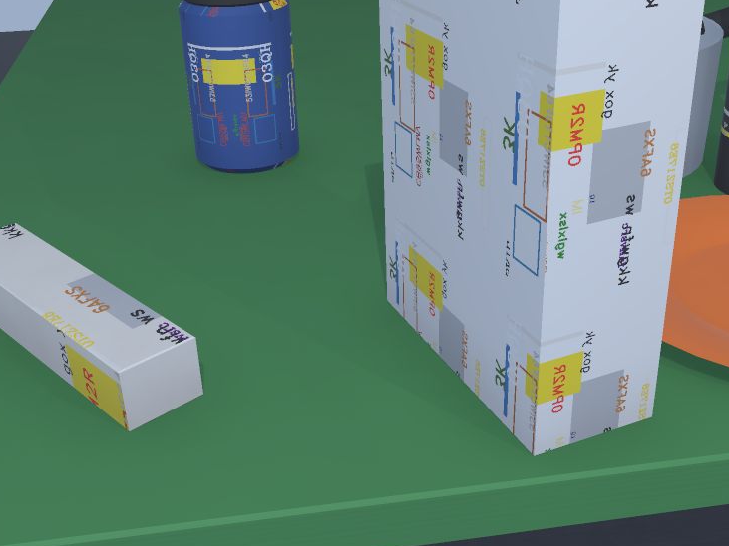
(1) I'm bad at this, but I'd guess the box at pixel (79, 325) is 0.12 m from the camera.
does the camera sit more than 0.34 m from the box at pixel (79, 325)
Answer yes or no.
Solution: Yes.
